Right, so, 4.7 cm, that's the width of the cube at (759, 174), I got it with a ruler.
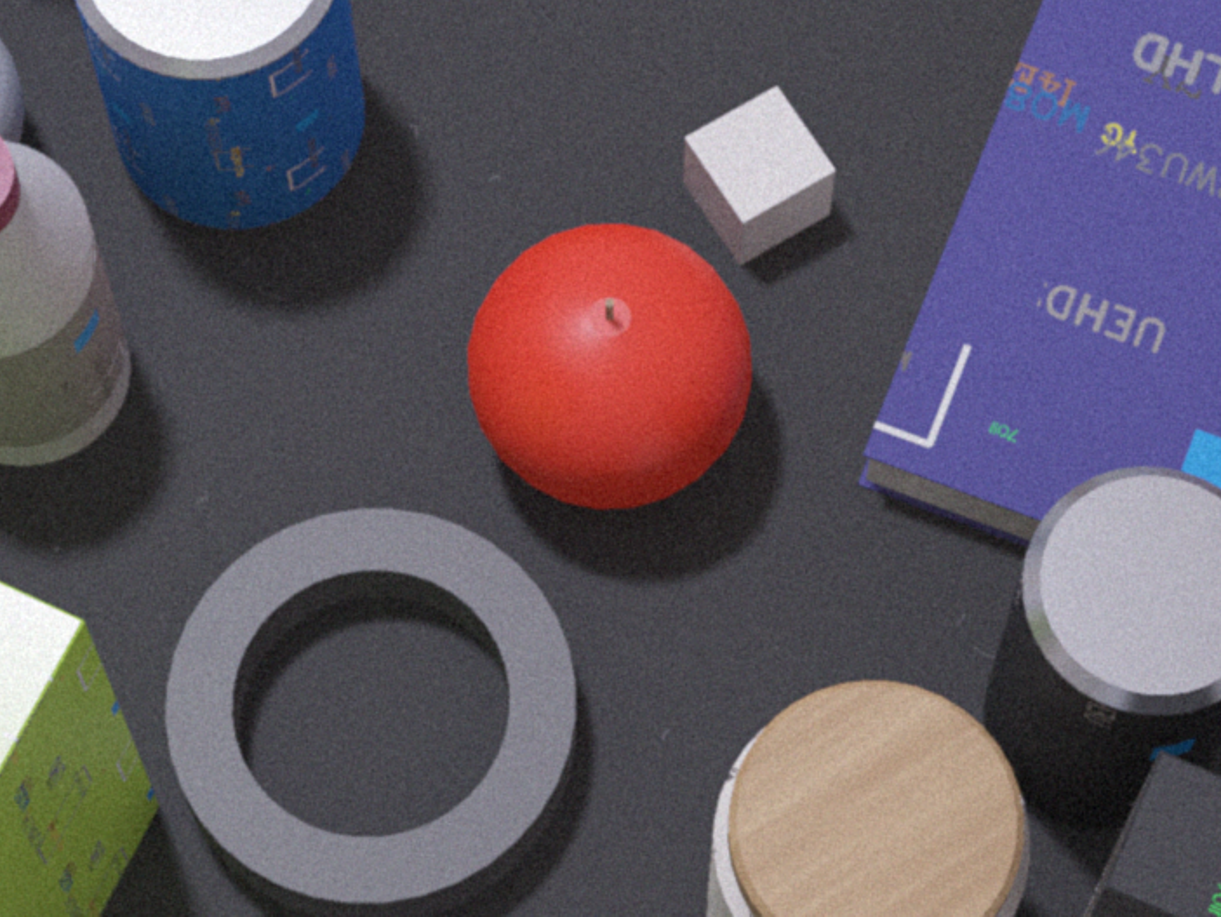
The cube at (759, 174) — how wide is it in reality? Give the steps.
Actual size = 4.7 cm (given)
Answer: 4.7 cm
